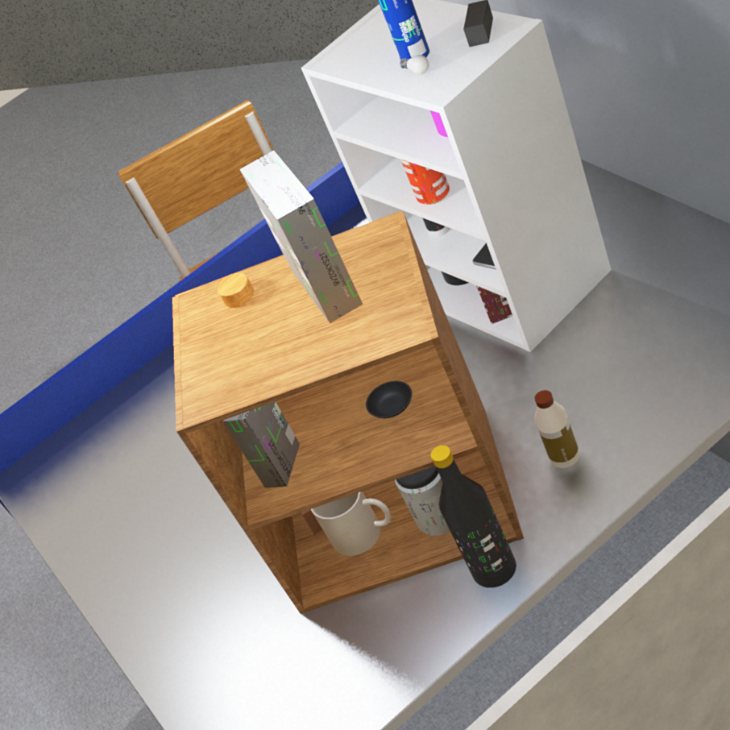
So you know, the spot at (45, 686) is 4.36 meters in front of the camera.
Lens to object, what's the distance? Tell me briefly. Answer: From what you told me, 4.36 meters.
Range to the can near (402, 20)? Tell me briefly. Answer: 2.66 meters from the camera.
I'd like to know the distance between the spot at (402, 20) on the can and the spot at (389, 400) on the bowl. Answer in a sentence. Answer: I get 0.82 meters.
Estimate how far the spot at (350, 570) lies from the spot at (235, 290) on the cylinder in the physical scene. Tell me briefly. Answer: Straight line: 0.7 meters.
